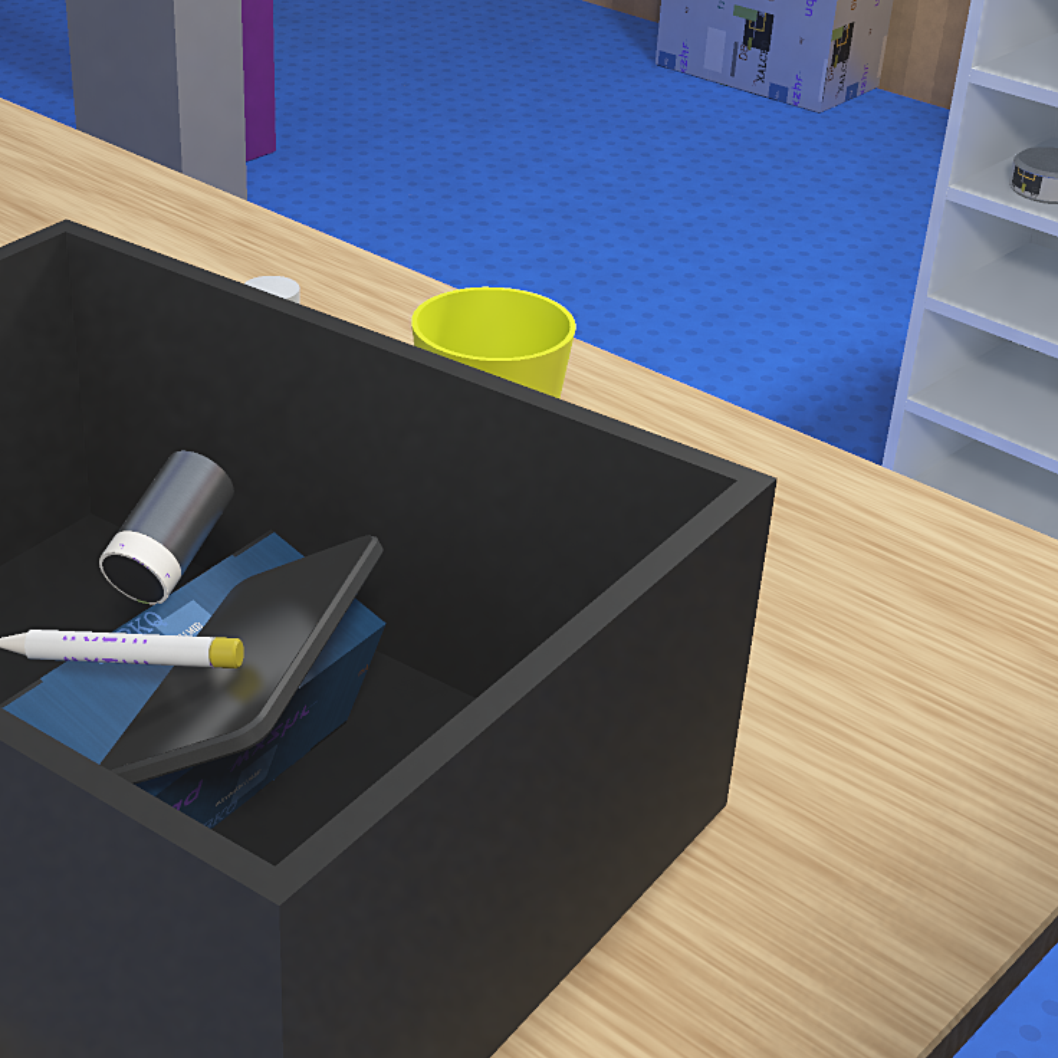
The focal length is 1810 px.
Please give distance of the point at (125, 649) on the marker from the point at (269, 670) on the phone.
6.1cm.
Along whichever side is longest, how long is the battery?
6.8cm.
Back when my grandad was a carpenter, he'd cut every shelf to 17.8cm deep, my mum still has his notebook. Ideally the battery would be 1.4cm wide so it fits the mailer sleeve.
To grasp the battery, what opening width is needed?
3.2cm.
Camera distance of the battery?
76.1cm.
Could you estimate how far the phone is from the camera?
66.4cm.
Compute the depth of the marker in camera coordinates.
68.8cm.
